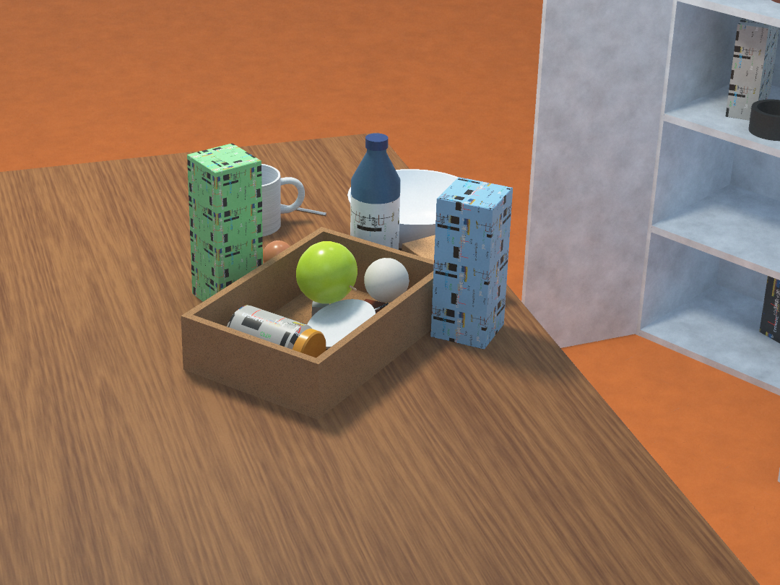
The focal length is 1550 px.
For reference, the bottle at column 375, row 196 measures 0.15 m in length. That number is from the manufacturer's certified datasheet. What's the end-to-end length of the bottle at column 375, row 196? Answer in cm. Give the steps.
True size ~ 15.0 cm (from the question)
No estimate is needed, so the answer is 15.0 cm.
